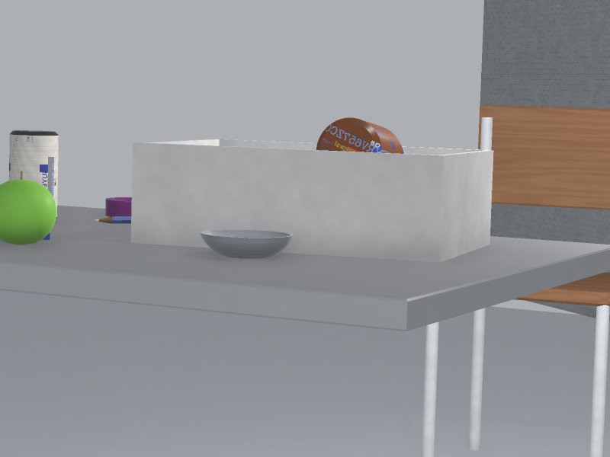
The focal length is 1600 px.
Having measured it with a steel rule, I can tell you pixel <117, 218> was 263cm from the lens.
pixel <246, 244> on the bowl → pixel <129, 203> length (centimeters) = 68
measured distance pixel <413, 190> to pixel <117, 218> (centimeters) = 64
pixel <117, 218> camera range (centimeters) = 263
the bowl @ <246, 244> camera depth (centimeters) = 212
